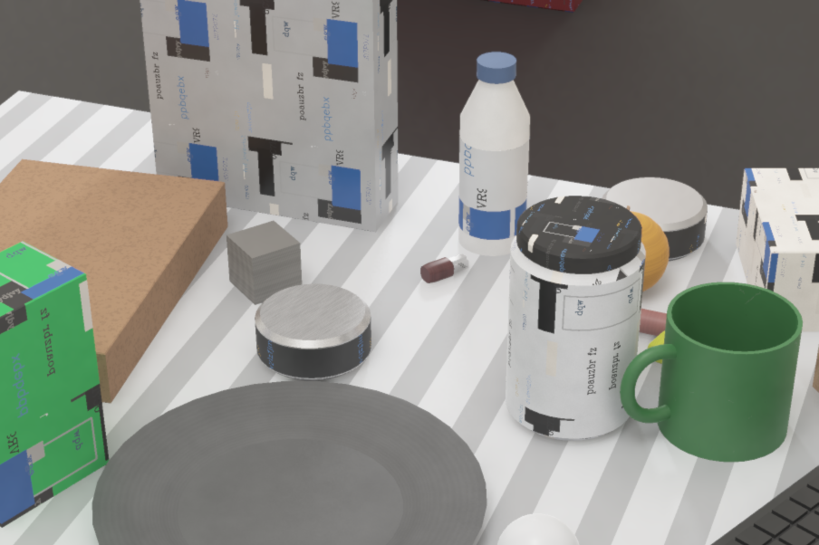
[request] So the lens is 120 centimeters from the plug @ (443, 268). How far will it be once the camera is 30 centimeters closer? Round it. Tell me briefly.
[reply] It works out to 90 centimeters.
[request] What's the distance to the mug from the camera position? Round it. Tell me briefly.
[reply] That's 100 centimeters.
